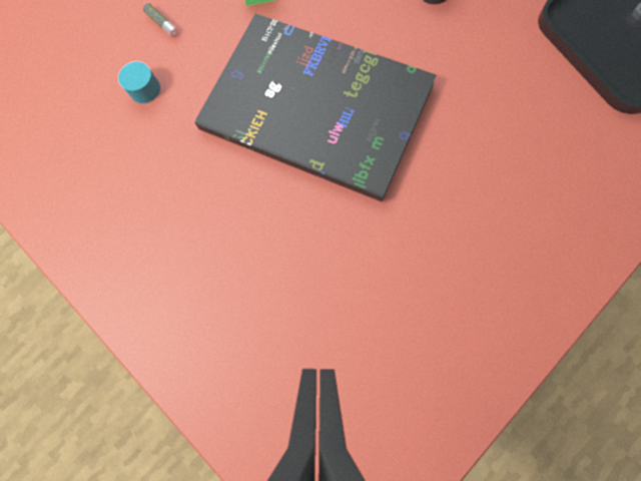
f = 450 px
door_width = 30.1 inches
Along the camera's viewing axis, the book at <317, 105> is 15.7 inches out.
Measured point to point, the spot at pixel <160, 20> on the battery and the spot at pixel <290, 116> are 6.8 inches apart.
